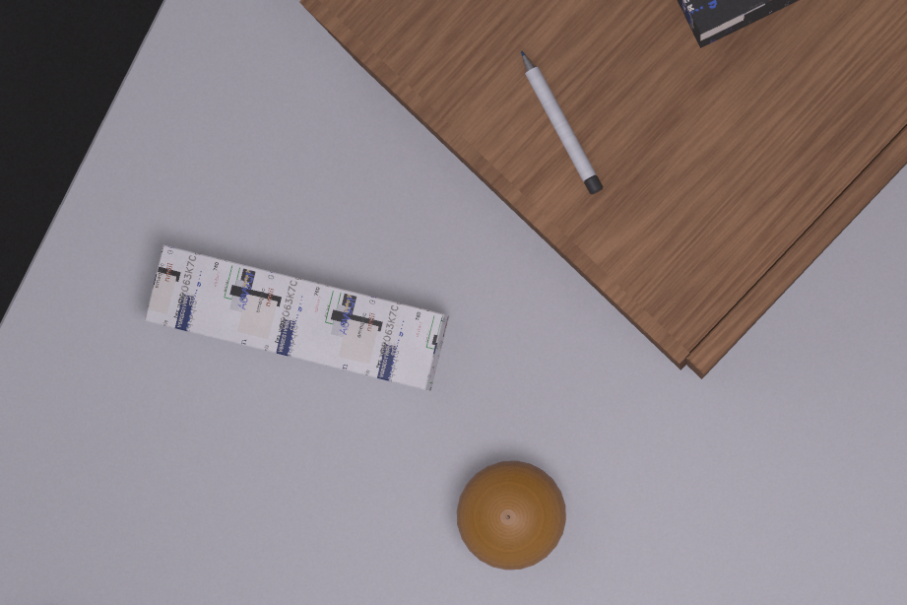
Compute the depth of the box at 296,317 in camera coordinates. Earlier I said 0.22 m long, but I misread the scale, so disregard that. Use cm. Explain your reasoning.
Real size ≈ 19.5 cm
Edges: (153, 282), (439, 353)
Apparent size = √((439 − 153)² + (353 − 282)²) = 295 px
Focal length ≈ 2660 px
Depth = focal length × real size / apparent size = 2660 × 19.5 / 295 = 175.8 cm
